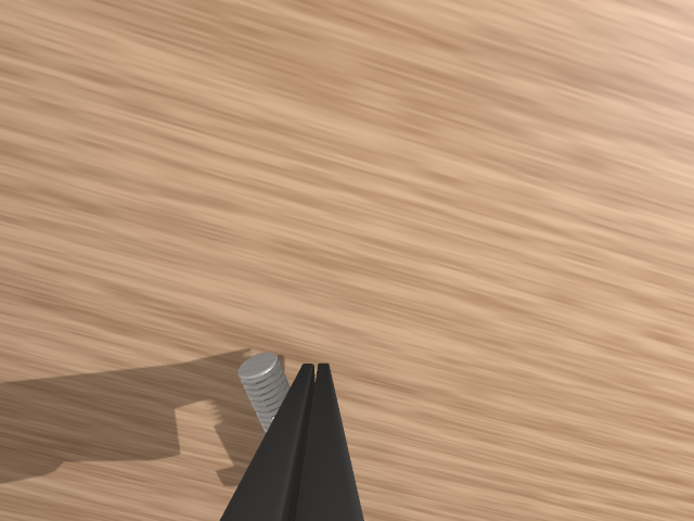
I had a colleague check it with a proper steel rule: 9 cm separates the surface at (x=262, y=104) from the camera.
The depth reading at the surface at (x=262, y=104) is 9 cm.
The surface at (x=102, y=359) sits 11 cm from the camera.
